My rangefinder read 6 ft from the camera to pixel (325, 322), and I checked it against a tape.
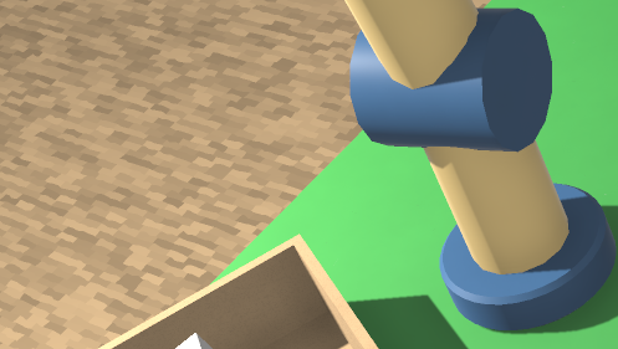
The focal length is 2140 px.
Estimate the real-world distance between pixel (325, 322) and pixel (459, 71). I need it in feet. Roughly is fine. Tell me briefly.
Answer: Straight line: 1 ft.
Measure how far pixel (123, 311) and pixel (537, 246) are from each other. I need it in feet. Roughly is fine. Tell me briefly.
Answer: Straight line: 7 ft.
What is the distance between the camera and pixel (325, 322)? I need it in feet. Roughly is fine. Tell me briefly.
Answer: It's 6 ft.
